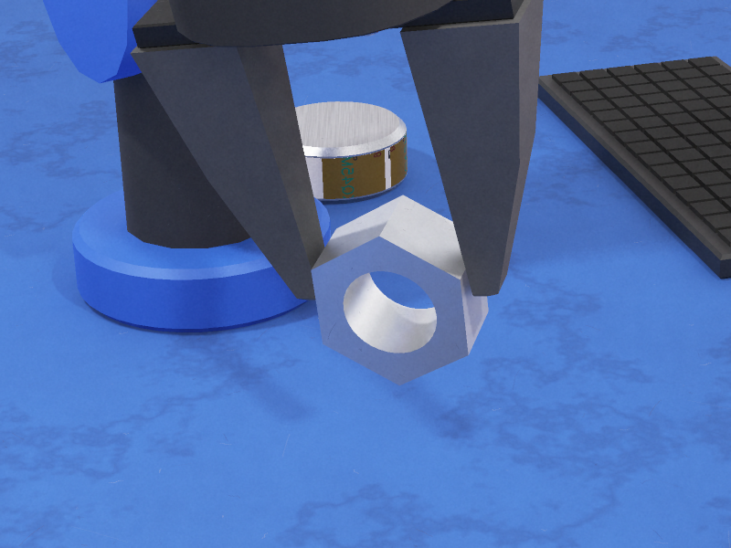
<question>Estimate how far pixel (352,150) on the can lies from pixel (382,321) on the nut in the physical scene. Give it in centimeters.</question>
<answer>About 59.2 cm</answer>
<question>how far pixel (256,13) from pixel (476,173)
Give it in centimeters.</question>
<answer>About 6.7 cm</answer>
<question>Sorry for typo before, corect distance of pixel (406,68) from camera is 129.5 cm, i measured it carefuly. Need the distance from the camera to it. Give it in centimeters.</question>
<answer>129.5 cm</answer>
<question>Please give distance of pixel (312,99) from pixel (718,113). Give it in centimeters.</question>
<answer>About 27 cm</answer>
